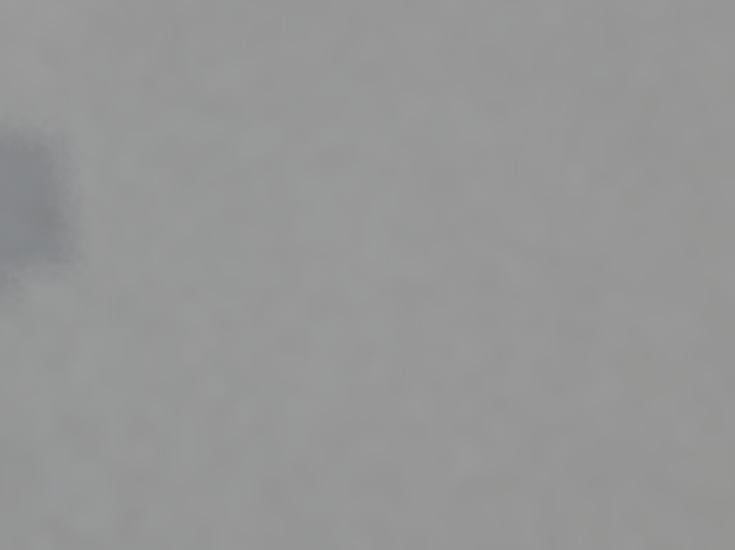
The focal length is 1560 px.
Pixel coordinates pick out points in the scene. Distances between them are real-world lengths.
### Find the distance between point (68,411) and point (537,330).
approx. 99 mm

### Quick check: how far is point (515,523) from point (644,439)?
approx. 32 mm

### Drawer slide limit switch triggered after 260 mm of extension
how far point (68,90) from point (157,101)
approx. 18 mm

